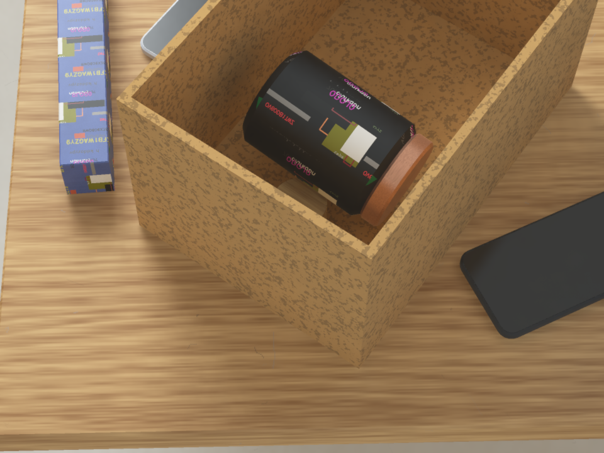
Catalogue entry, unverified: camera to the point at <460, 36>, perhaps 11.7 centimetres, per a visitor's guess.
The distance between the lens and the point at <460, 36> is 117 centimetres.
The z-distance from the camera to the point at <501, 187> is 110.6 centimetres.
